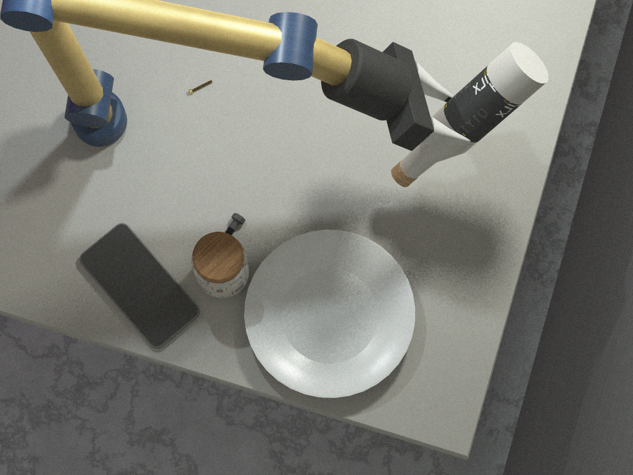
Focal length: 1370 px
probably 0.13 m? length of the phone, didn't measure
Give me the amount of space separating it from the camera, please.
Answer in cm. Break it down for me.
Real size ≈ 15.9 cm
Opposite edges: (99, 238), (179, 332)
Size in pixels = √((179 - 99)² + (332 - 238)²) = 123 px
Depth = focal length · real size / size in pixels = 1370 · 15.9 / 123 = 177.1 cm
